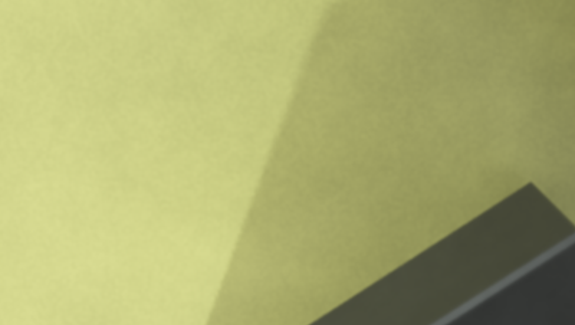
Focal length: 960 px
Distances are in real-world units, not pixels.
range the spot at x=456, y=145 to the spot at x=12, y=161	7.3 centimeters
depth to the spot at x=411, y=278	15.3 centimeters
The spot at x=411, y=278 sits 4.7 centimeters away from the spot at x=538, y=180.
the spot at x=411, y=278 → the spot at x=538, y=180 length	4.7 centimeters
